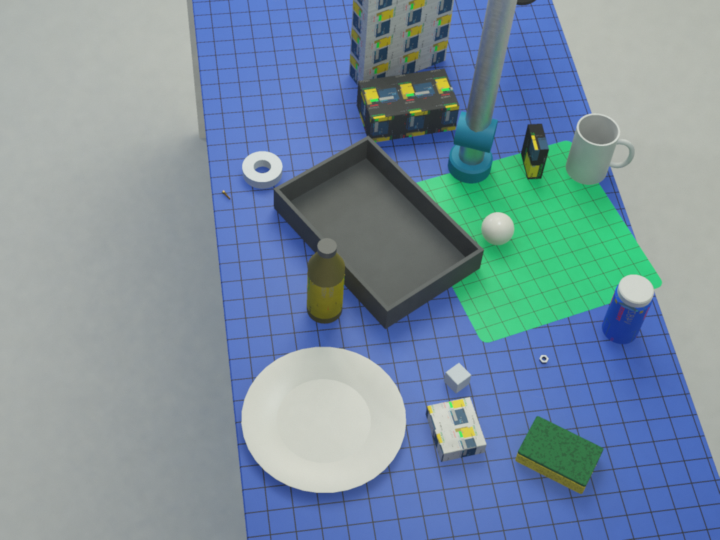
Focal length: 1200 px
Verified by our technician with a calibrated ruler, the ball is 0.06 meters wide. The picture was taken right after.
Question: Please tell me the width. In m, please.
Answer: 0.06 meters

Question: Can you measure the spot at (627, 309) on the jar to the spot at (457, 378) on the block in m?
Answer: 0.32 meters

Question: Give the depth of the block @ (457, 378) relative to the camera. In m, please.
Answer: 2.06 meters

